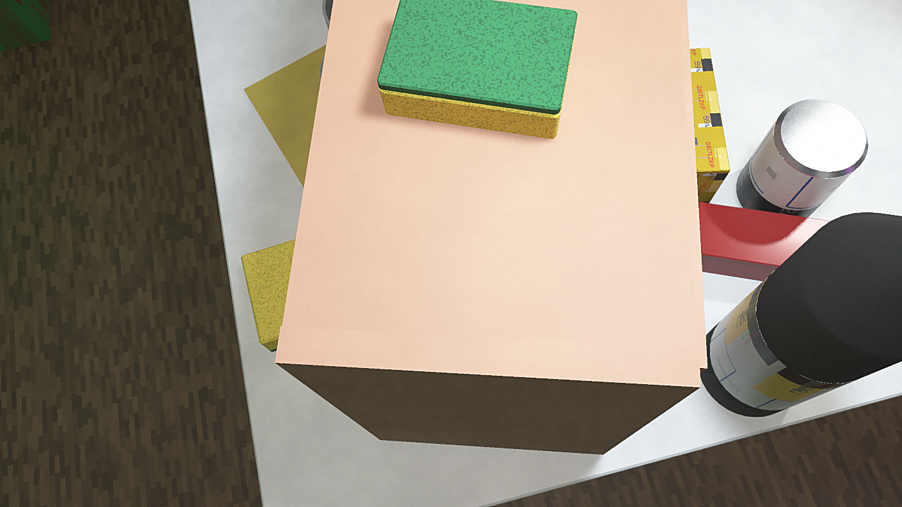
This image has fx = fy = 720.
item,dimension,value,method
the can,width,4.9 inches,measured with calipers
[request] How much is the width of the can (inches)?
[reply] 4.9 inches
